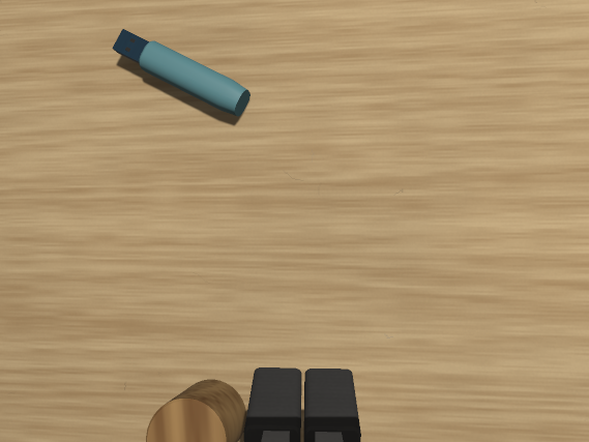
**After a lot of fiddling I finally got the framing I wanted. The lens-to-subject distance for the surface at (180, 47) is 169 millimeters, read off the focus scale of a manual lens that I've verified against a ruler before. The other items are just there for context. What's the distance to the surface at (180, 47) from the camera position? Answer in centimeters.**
The answer is 16.9 centimeters.

